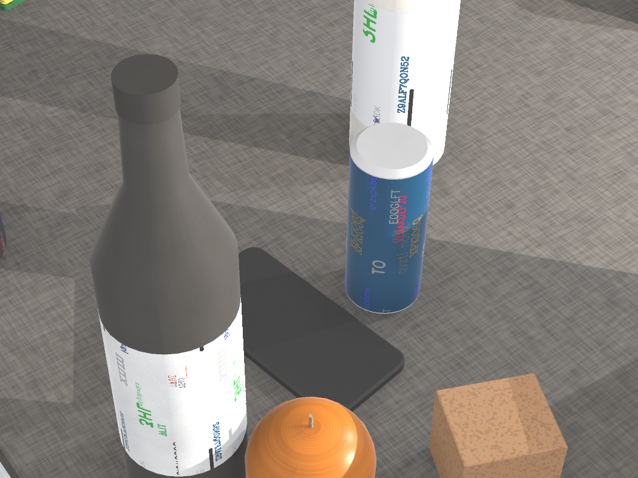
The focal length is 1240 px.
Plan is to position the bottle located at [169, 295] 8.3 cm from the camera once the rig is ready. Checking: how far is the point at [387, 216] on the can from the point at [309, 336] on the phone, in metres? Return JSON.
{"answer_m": 0.105}
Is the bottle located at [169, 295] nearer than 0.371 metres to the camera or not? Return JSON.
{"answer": false}
